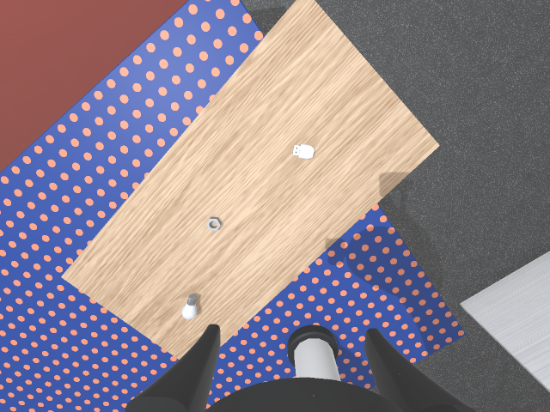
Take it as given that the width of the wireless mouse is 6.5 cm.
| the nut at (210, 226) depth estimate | 45.3 cm |
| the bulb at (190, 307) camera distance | 47.7 cm |
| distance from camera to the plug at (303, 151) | 42 cm |
